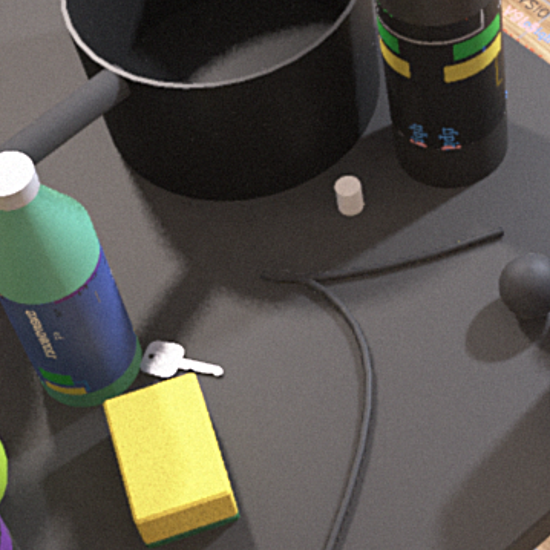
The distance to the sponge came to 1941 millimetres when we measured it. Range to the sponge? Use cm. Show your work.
Distance = 194.1 cm (from the question)
There's nothing to calculate: the depth is 194.1 cm.
